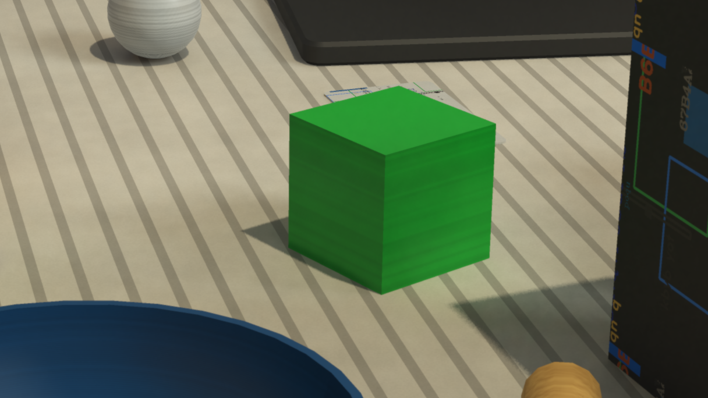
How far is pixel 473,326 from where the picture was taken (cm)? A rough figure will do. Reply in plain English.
Around 69 centimetres.
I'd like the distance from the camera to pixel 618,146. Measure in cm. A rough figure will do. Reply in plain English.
Estimated at 86 centimetres.
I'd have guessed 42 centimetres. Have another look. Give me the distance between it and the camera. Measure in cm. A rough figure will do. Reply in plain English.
It's roughly 86 centimetres from the lens.
